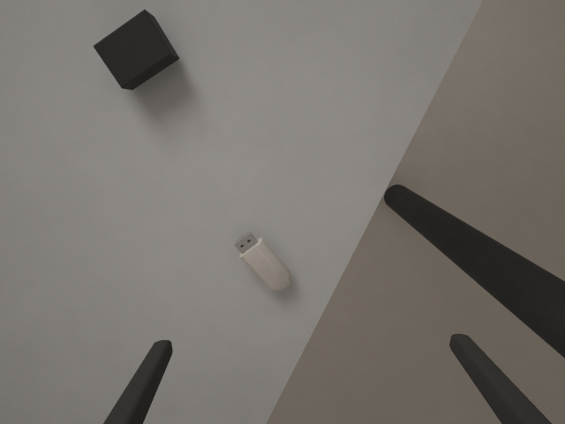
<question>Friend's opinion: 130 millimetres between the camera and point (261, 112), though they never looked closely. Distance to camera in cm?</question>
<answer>18.5cm</answer>
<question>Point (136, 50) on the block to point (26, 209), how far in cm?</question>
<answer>13.6cm</answer>
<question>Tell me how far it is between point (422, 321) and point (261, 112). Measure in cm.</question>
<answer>134.7cm</answer>
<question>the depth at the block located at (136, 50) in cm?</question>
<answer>16cm</answer>
